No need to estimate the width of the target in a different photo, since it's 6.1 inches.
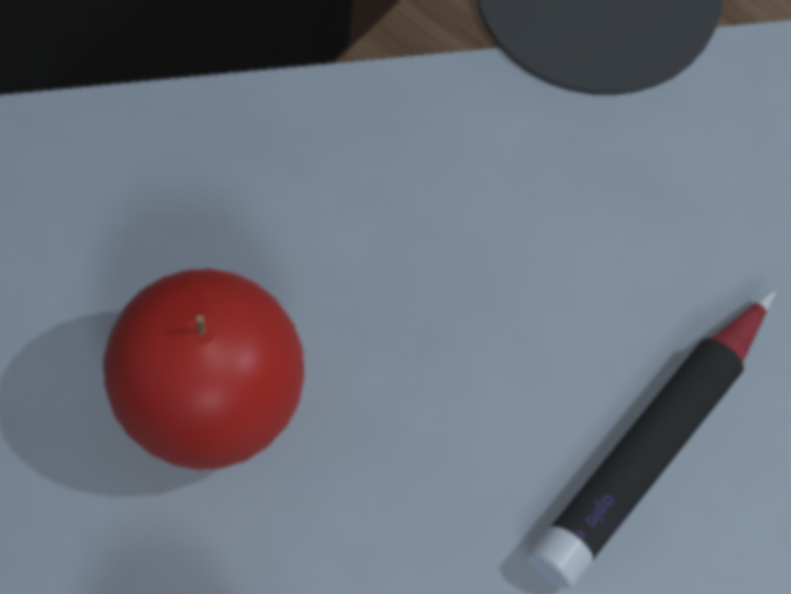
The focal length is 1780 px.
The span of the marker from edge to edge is 0.7 inches.
